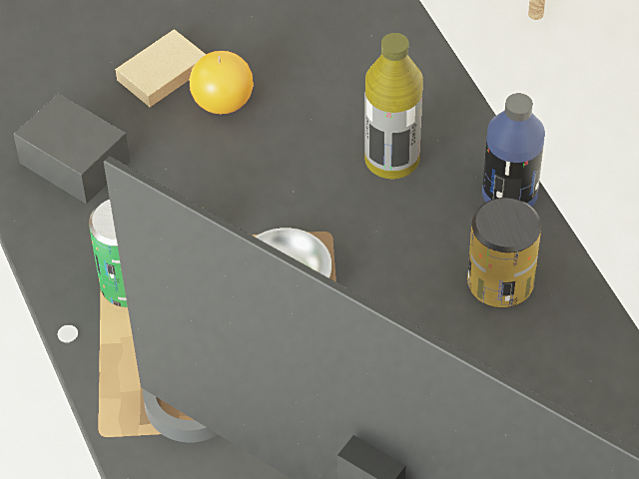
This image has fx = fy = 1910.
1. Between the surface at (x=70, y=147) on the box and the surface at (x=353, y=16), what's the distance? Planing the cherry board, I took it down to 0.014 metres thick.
About 0.42 metres.
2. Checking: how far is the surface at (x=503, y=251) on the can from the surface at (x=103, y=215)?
About 0.43 metres.
